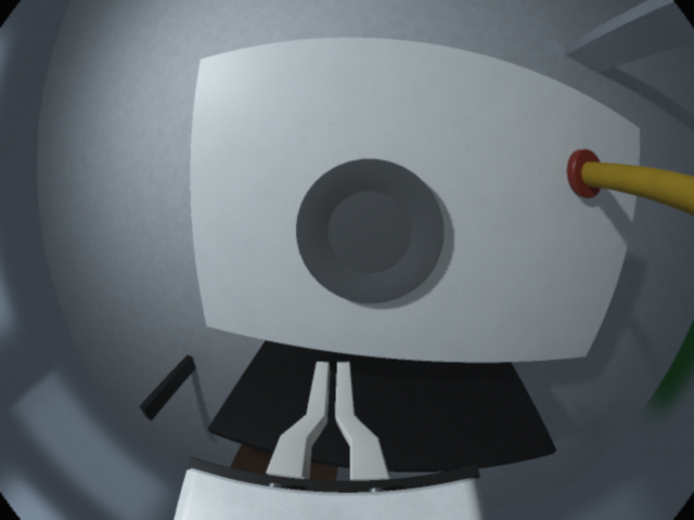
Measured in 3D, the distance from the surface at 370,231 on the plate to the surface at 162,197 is 64.5in.
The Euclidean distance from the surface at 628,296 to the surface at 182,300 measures 135.8in.
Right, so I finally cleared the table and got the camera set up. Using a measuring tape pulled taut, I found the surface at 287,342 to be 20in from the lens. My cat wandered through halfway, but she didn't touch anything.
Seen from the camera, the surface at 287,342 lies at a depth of 20in.
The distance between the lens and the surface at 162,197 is 55.6in.
